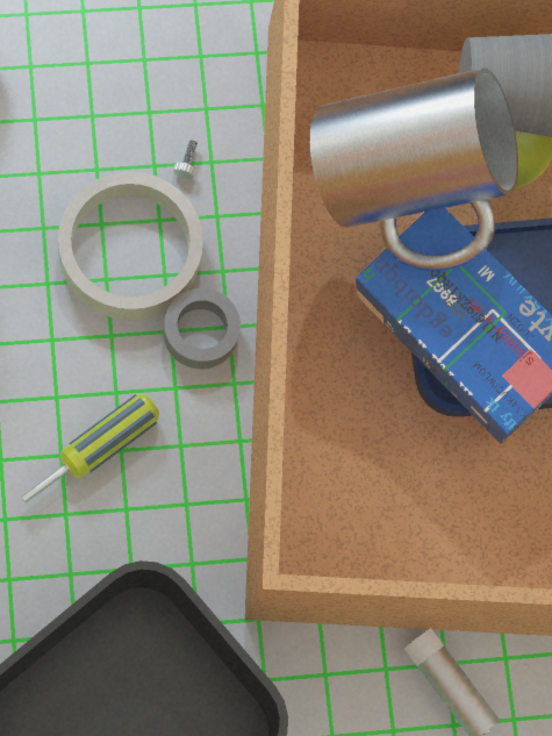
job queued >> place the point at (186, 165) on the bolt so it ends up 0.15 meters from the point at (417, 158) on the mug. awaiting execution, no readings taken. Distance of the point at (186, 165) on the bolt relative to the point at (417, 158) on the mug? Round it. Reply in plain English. Straight-line distance, the point at (417, 158) on the mug to the point at (186, 165) on the bolt: 0.2 meters.
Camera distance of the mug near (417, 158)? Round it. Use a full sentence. The distance from the camera to the mug near (417, 158) is 1.16 meters.
